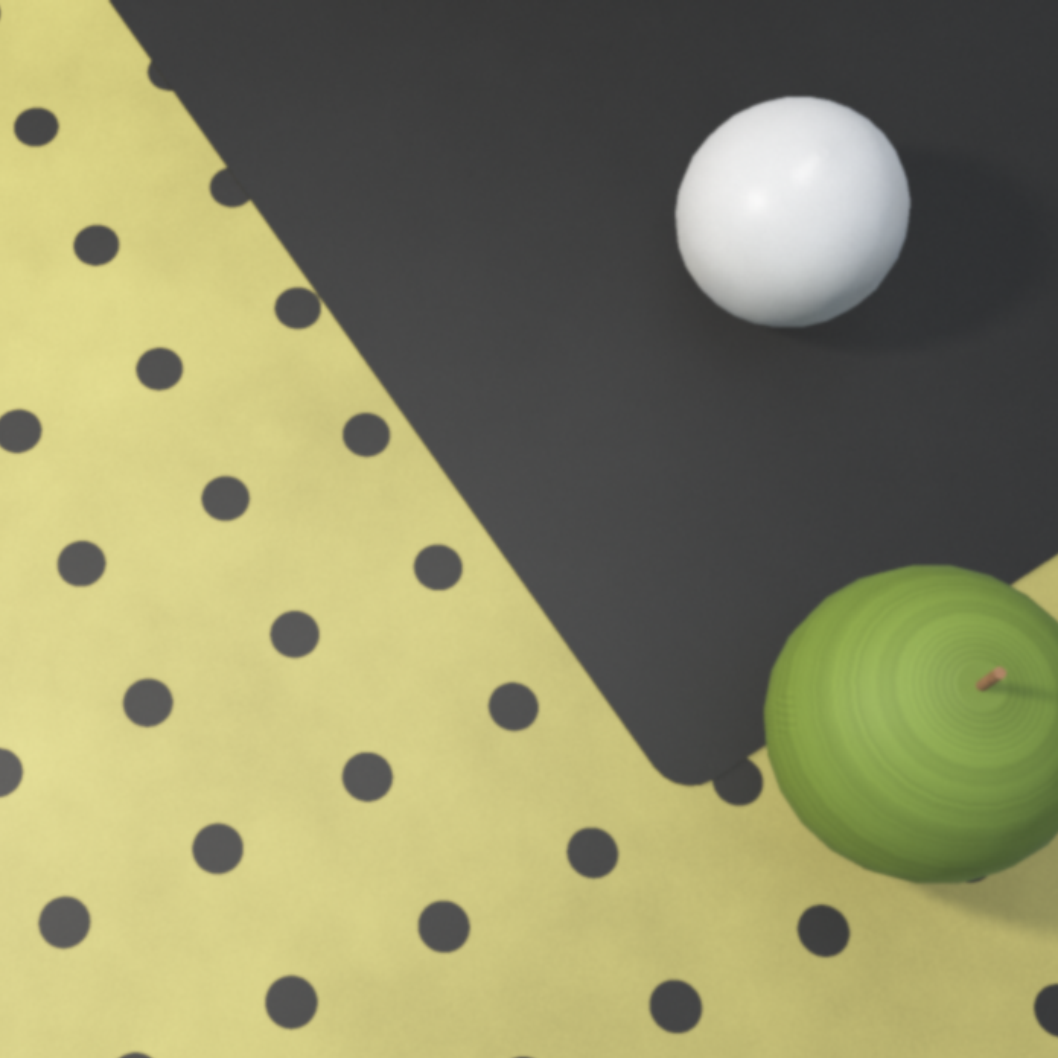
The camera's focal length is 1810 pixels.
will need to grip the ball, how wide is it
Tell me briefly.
I'd estimate 55 mm.
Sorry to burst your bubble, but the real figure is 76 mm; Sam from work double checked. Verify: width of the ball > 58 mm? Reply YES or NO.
YES.
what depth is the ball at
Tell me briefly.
Depth: 596 mm.
